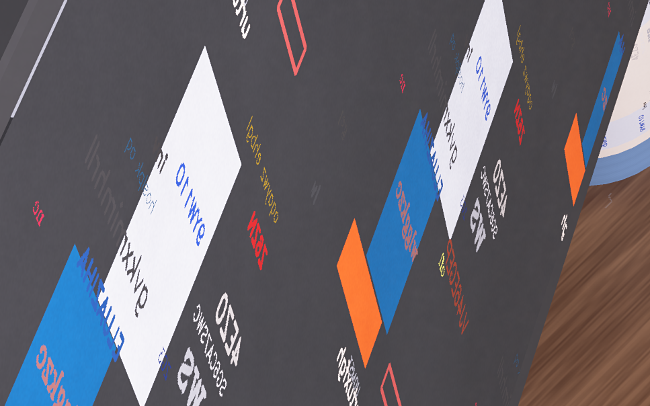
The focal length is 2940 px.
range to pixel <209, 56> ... 0.546m
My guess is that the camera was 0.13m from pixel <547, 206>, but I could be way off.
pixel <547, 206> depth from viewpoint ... 0.816m
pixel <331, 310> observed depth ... 0.642m
